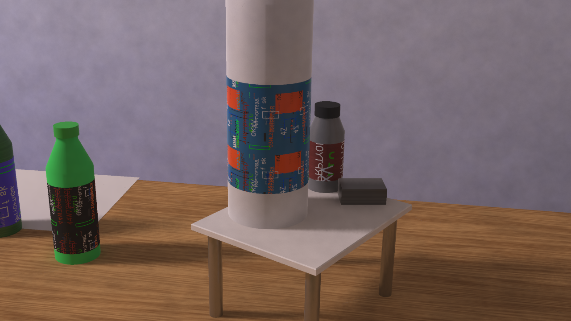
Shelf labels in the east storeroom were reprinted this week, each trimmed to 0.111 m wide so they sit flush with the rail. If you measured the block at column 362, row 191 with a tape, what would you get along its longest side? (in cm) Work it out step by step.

Depth ≈ 78.6 cm
Opposite edges: (337, 191), (386, 191)
Apparent span = 386 − 337 = 49 px
Focal length ≈ 690 px
True span = depth × apparent span ÷ focal length = 78.6 × 49 ÷ 690 = 5.6 cm
